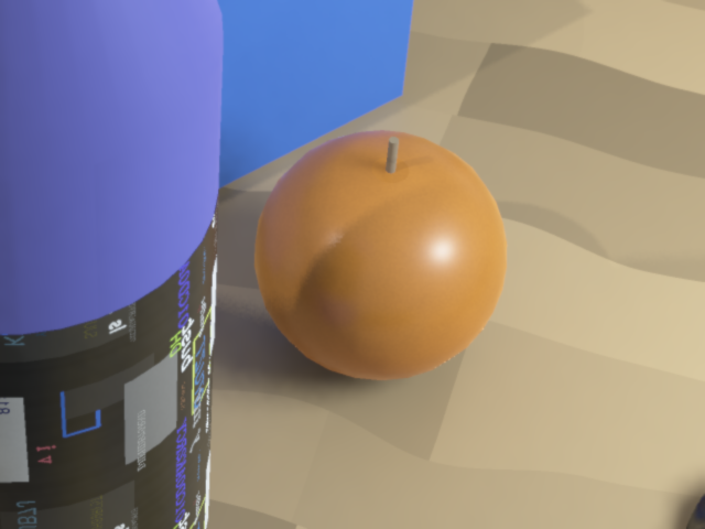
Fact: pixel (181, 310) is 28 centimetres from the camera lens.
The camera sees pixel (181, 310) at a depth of 28 centimetres.
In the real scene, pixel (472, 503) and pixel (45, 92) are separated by 18 centimetres, point to point.
